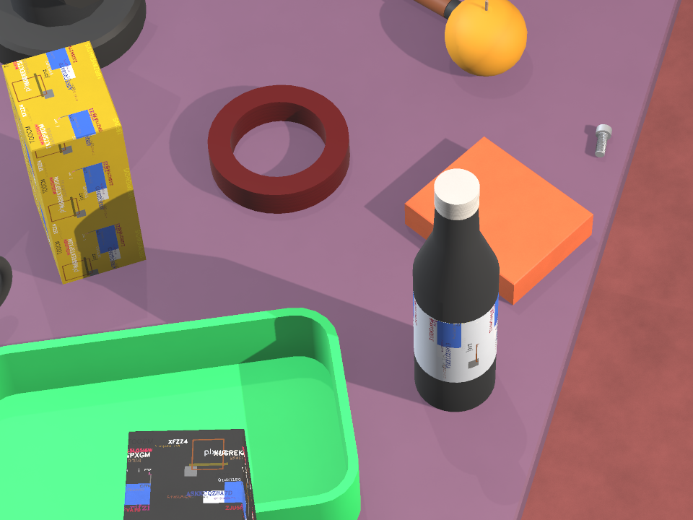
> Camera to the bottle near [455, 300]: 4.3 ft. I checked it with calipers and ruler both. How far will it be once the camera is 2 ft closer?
2.3 ft
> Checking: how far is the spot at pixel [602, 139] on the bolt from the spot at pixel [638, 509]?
2.2 ft
